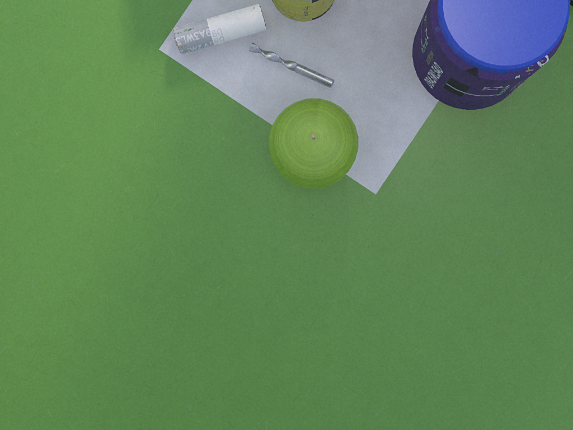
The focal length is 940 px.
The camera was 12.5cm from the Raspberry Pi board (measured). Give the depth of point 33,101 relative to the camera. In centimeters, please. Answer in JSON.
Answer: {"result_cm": 75.1}
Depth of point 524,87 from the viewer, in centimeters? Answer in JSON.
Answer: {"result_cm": 73.9}
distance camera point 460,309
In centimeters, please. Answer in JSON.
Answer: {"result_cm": 73.2}
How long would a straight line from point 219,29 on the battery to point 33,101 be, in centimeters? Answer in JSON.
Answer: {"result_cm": 16}
